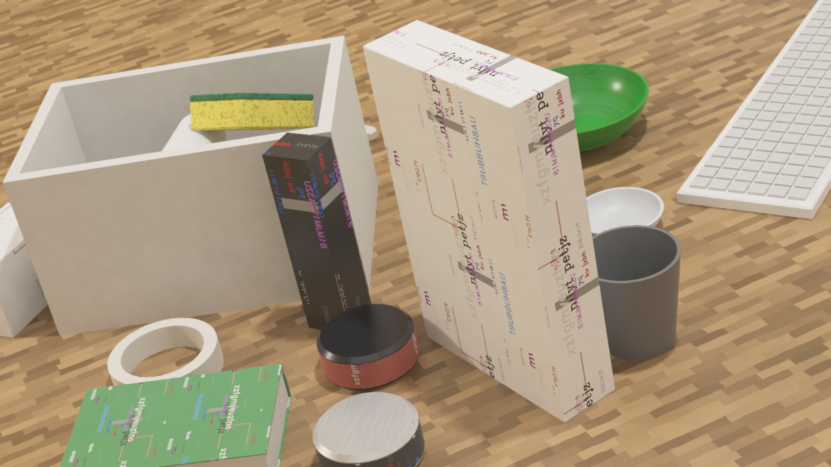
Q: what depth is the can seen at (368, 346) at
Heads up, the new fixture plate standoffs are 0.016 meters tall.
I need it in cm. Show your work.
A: Physical size ≈ 8.3 cm
Edge pixels: (320, 358), (415, 335)
Size in pixels = √((415 − 320)² + (358 − 335)²) = 98 px
Focal length ≈ 1550 px
Distance from the camera = focal length × physical size ÷ size in pixels = 1550 × 8.3 ÷ 98 = 131.3 cm
